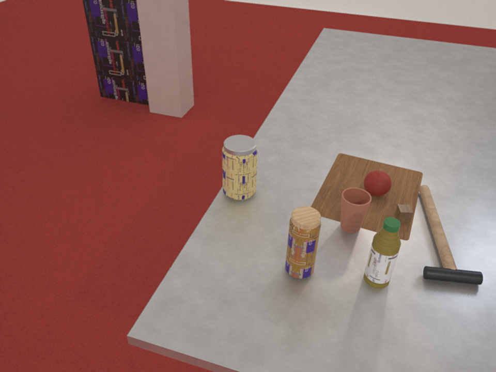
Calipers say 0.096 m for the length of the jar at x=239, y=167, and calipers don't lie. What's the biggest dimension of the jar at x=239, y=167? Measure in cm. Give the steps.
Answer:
Real span ≈ 9.6 cm (as stated)
No estimate is needed, so the answer is 9.6 cm.
